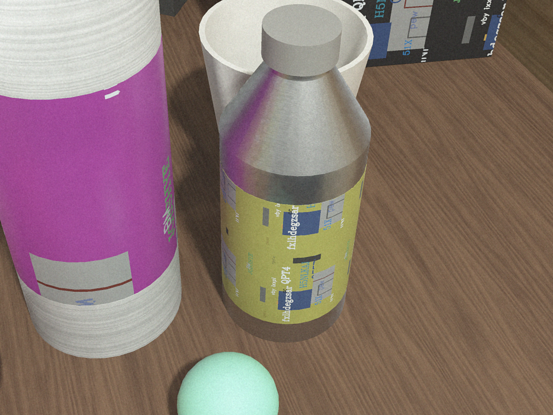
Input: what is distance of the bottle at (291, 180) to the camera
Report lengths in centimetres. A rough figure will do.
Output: 29
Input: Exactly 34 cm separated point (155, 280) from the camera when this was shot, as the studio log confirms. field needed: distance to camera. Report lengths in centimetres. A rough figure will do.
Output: 34
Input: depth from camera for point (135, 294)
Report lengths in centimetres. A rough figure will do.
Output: 33
